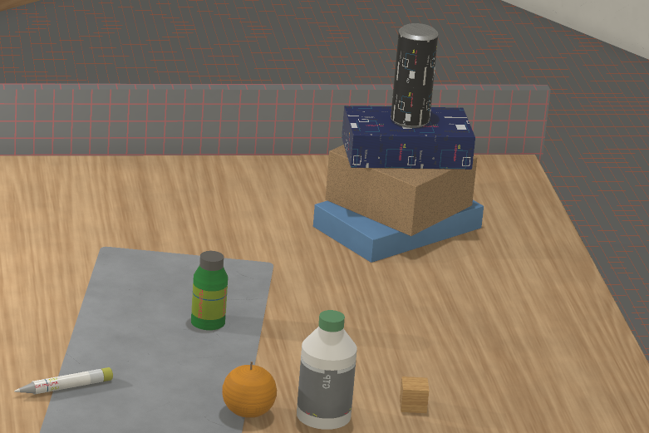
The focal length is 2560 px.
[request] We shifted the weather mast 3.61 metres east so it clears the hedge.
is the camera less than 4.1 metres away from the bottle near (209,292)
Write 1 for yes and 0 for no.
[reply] 1
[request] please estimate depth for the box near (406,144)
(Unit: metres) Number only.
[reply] 3.44
